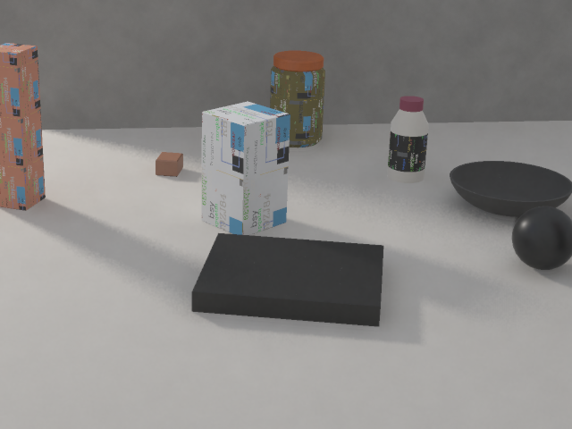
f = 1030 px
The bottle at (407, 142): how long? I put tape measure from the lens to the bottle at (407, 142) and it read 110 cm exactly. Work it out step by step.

Distance from the camera = 110.0 cm (as stated)
Edge pixels: (405, 182), (412, 95)
Apparent span = sqrt((412 - 405)**2 + (182 - 95)**2) = 87 px
True span = distance from the camera * apparent span / focal length = 110.0 * 87 / 1030 = 9.3 cm
